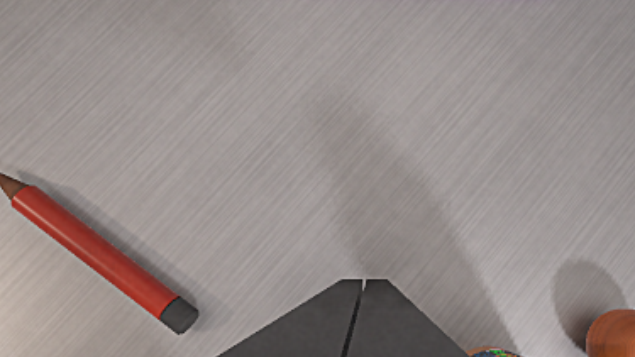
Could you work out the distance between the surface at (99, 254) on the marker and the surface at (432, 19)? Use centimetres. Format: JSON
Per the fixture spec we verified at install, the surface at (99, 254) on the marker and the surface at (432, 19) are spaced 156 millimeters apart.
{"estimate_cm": 15.6}
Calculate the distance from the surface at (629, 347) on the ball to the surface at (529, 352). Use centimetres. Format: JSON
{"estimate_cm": 3.7}
